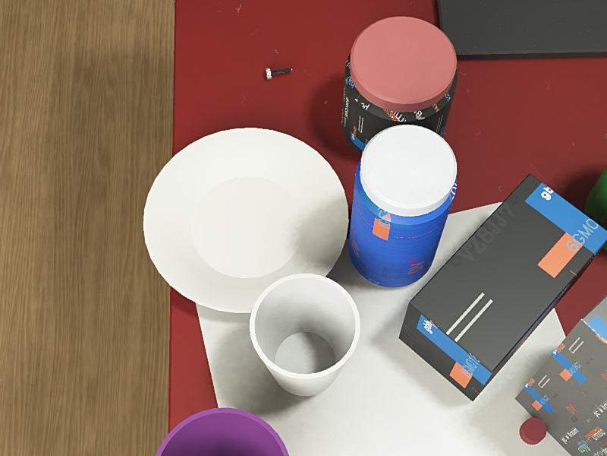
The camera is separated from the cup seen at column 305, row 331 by 65.6 cm.
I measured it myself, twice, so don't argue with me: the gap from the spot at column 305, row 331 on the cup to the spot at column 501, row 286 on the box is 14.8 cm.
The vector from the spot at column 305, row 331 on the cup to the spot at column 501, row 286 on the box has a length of 14.8 cm.
